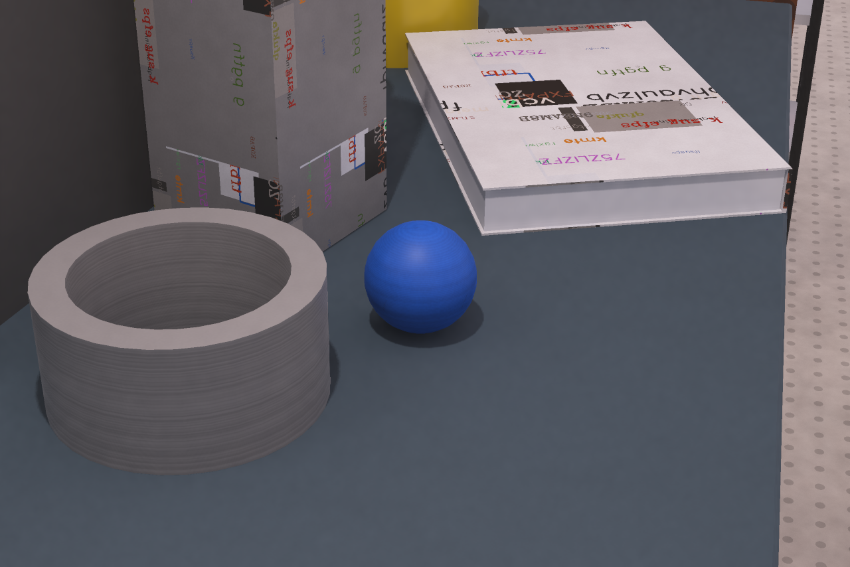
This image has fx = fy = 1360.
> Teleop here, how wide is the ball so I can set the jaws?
4.1 cm.
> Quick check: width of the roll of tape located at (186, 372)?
9.6 cm.
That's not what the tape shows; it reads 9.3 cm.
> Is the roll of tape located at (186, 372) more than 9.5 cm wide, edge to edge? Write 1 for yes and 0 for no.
0
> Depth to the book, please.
62.1 cm.
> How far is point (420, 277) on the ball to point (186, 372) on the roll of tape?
10.2 cm.
